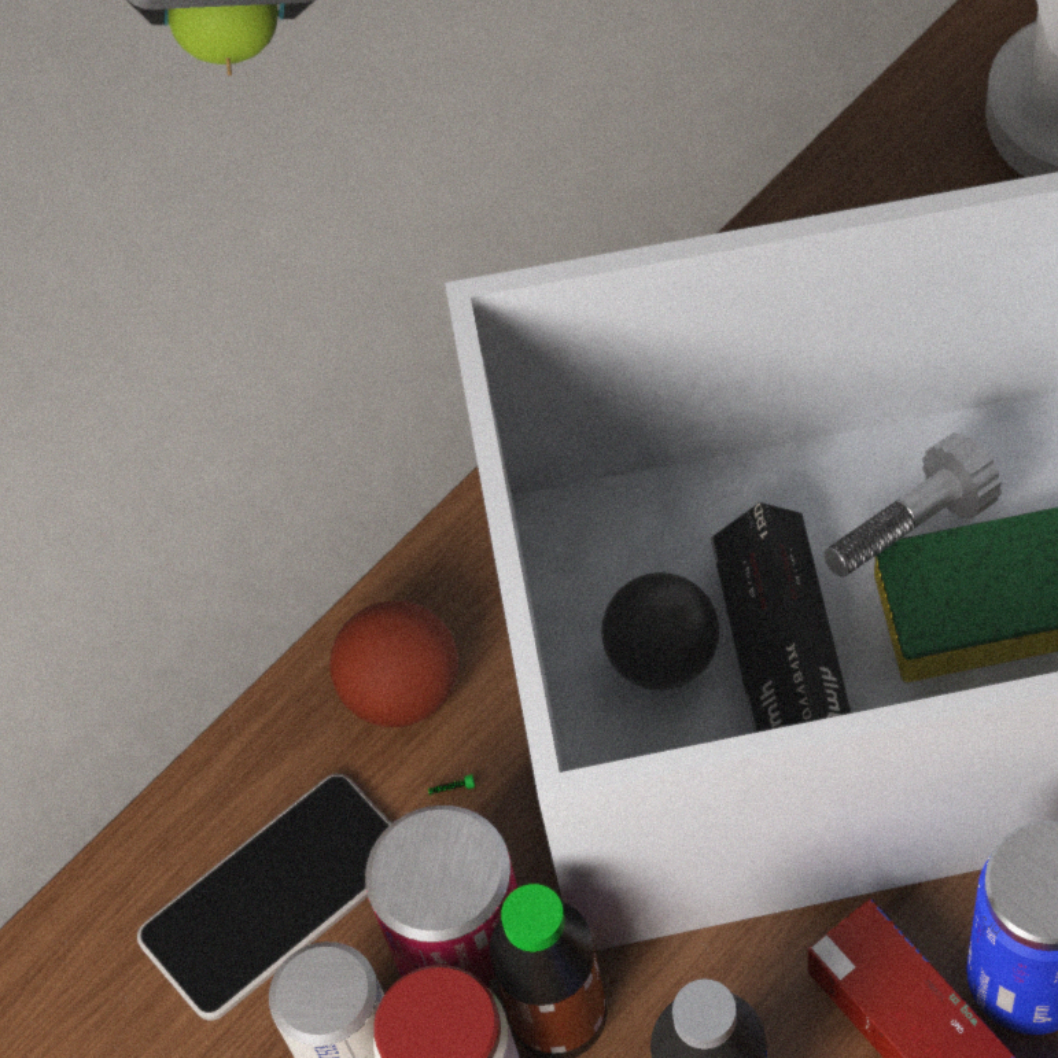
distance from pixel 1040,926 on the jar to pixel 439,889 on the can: 0.31m
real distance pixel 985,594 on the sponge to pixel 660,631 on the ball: 0.19m
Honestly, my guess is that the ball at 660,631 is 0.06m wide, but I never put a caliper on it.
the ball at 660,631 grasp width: 0.07m
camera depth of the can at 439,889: 1.39m
